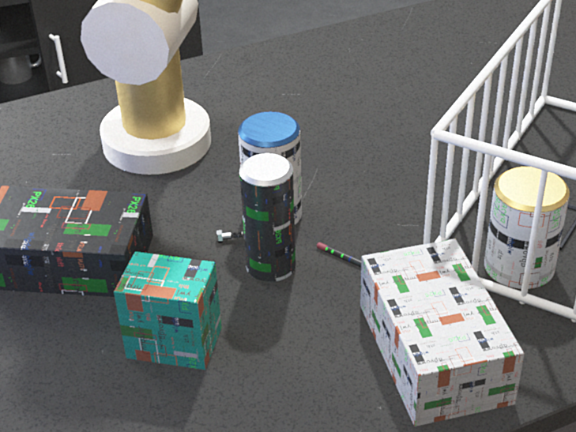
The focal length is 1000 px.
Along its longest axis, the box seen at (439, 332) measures 17.8 centimeters.
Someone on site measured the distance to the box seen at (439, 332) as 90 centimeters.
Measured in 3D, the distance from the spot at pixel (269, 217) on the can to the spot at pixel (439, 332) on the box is 21.1 centimeters.
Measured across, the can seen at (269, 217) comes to 5.1 centimeters.
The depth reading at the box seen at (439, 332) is 90 centimeters.
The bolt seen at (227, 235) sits 110.2 centimeters from the camera.
